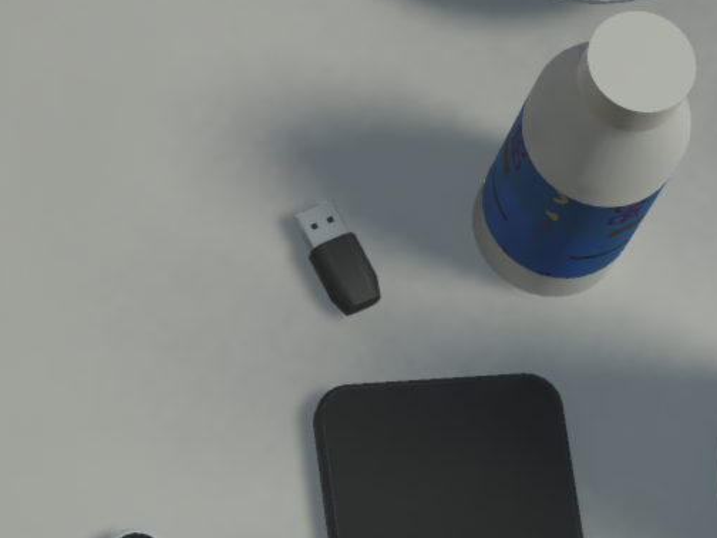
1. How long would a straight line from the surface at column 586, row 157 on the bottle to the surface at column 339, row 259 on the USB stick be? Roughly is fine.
10 centimeters
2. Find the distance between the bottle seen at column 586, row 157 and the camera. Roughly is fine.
107 centimeters
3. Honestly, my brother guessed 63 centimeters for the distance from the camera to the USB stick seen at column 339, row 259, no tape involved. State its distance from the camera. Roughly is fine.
113 centimeters
